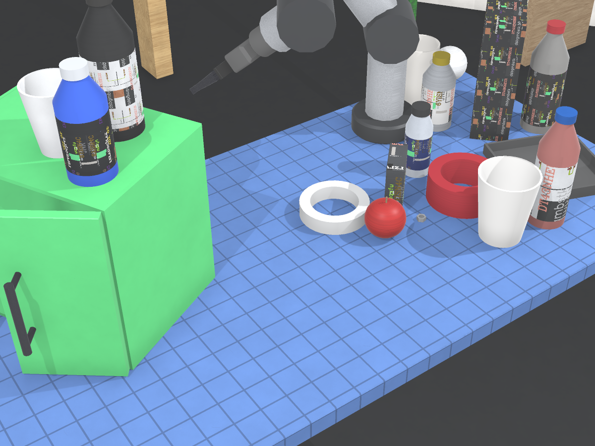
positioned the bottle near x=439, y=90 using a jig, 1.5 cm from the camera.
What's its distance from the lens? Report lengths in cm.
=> That 1.5 cm doesn't fit this picture. I'd estimate 151.4 cm.
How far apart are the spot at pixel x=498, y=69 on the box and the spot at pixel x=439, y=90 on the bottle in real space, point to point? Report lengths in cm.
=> 10.9 cm
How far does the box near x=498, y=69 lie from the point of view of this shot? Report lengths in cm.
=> 145.5 cm
